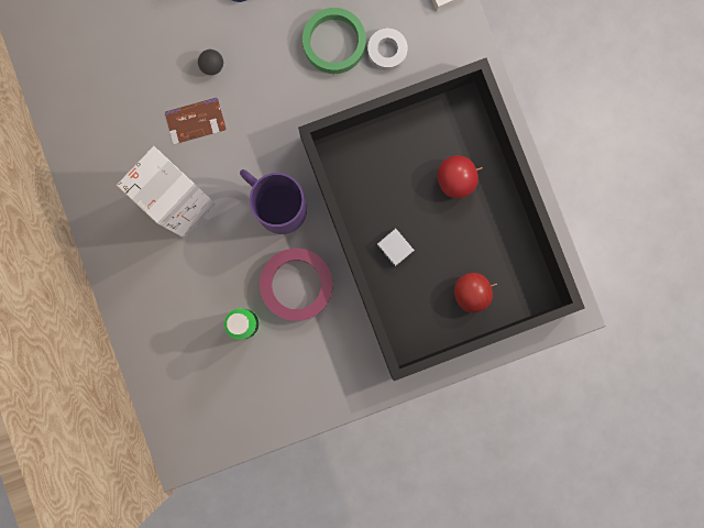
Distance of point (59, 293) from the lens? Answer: 1.26 metres
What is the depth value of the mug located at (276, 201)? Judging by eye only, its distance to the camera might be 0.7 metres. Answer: 1.44 metres
